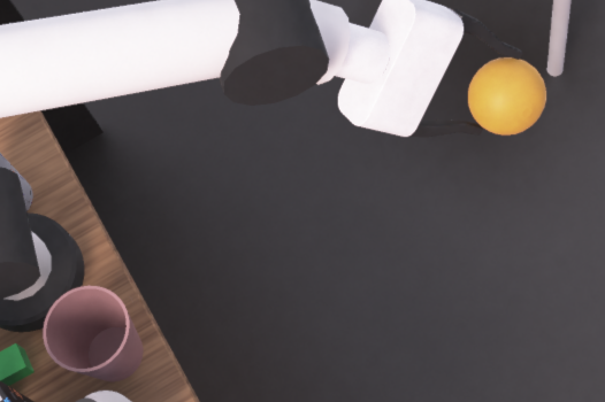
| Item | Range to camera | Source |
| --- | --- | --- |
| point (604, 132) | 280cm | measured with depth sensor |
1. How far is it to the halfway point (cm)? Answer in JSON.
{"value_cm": 140}
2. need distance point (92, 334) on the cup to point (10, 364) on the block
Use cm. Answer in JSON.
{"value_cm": 11}
